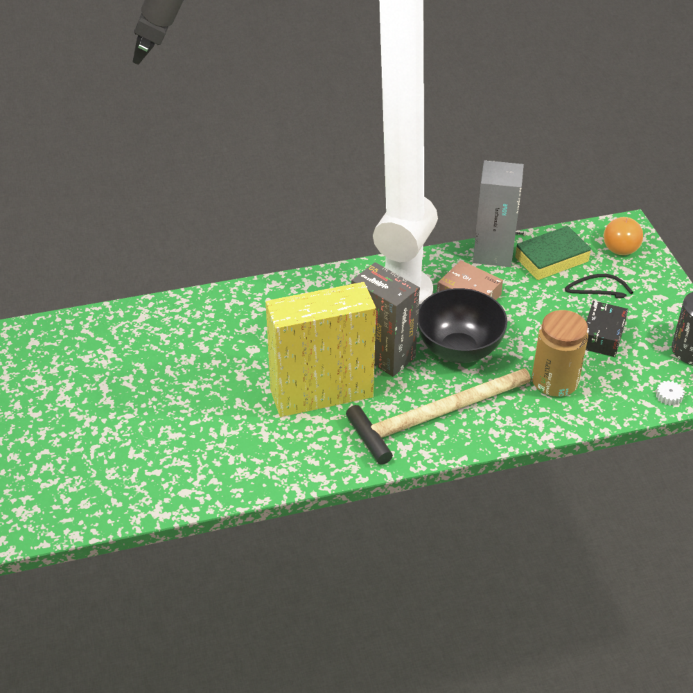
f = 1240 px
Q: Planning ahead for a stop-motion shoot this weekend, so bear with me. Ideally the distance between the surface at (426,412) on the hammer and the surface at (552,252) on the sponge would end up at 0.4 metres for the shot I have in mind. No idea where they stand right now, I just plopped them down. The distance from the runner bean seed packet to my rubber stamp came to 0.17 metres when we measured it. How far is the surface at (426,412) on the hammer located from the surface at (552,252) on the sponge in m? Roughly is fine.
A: 0.5
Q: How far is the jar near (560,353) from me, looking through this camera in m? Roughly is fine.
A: 2
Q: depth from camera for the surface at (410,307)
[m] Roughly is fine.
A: 2
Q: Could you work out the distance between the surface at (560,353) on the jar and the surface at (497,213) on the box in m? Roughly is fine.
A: 0.3
